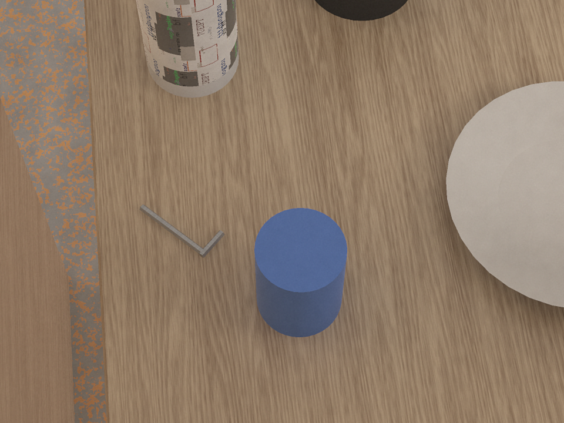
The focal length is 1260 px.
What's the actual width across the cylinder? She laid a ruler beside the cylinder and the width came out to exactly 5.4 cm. 5.4 cm.
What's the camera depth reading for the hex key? Around 85 cm.
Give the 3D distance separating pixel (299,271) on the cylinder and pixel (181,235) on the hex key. Around 12.2 cm.
